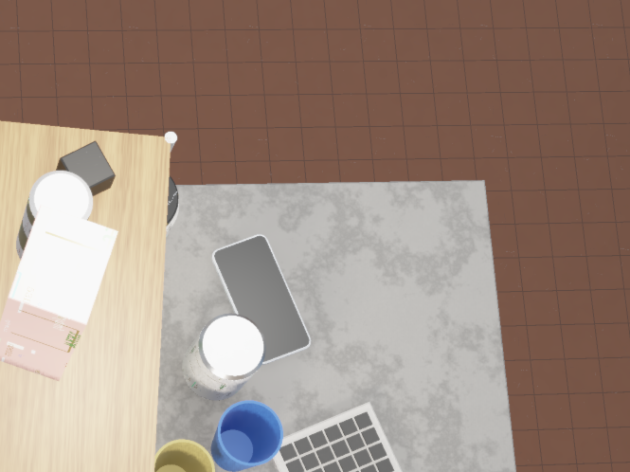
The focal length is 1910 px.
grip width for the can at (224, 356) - 0.07 metres
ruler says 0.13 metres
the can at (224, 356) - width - 0.13 metres
